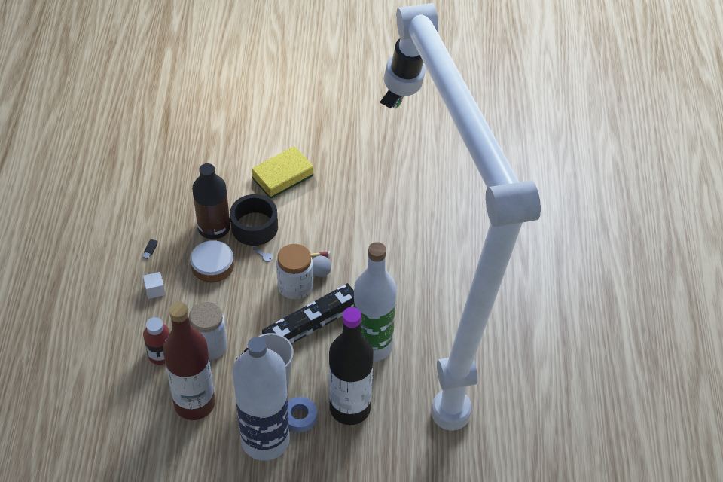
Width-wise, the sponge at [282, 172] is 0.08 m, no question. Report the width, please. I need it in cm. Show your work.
Real span ≈ 8.0 cm (given)
So the width is 8.0 cm.
